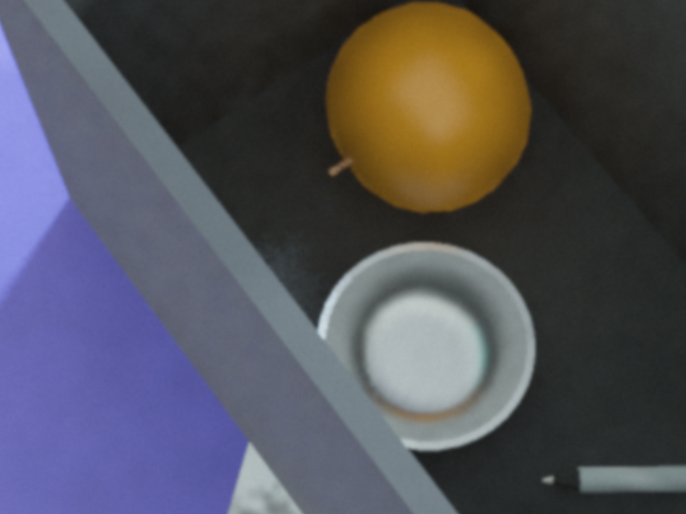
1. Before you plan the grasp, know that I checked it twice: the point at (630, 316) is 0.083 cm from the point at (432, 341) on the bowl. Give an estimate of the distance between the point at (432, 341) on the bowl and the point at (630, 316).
That 0.083 cm doesn't fit this picture. I'd estimate 0.083 m.
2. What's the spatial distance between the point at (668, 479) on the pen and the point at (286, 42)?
0.238 m.
